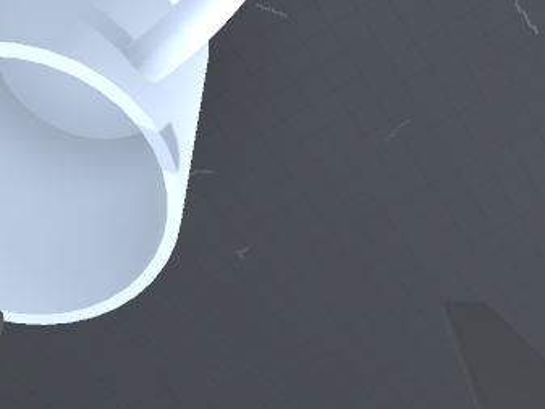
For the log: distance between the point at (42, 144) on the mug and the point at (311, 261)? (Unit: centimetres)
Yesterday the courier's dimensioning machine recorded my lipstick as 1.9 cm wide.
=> 10.5 cm
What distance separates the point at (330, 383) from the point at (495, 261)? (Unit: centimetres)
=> 8.5 cm
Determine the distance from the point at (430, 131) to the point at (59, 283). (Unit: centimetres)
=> 13.3 cm
